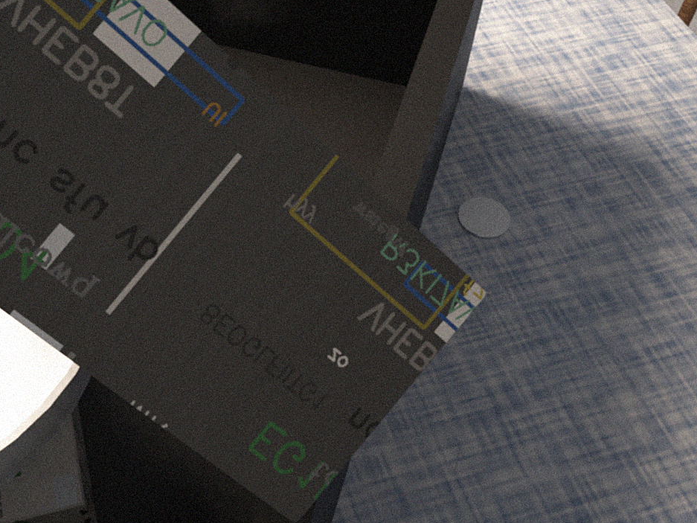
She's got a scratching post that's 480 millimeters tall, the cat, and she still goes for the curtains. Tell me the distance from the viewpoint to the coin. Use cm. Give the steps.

True size ~ 2.5 cm
Opposite edges: (459, 209), (508, 226)
Apparent size = sqrt((508 - 459)**2 + (226 - 209)**2) = 52 px
Focal length ~ 890 px
Depth = focal length * true size / apparent size = 890 * 2.5 / 52 = 42.8 cm
